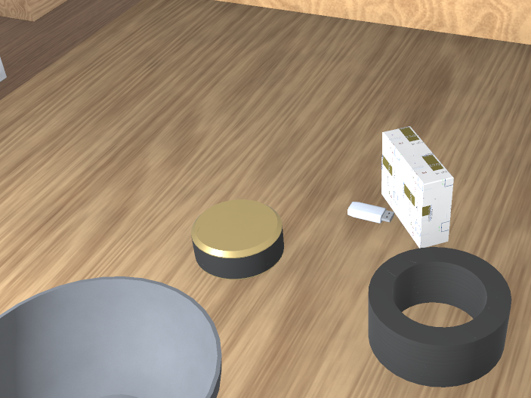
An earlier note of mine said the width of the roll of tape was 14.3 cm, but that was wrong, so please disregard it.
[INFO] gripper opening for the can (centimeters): 8.2
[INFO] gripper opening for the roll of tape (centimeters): 10.9
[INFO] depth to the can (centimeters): 70.9
